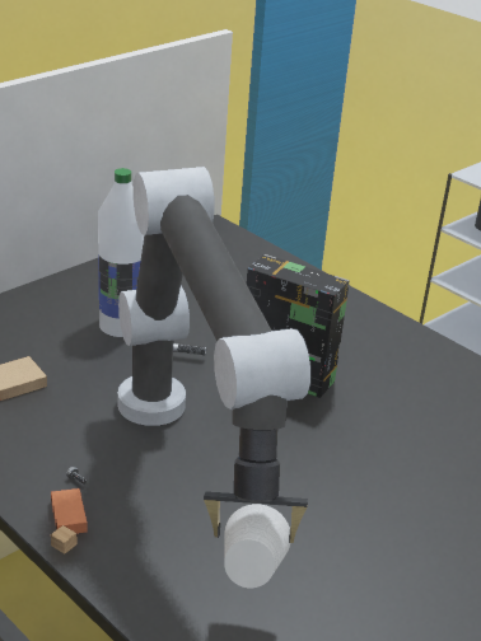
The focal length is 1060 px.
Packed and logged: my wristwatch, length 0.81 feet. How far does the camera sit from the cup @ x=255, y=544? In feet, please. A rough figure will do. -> The camera sees the cup @ x=255, y=544 at a depth of 4 feet.
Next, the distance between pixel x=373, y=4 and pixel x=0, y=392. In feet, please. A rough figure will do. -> Measured in 3D, the distance from pixel x=373, y=4 to pixel x=0, y=392 is 17 feet.
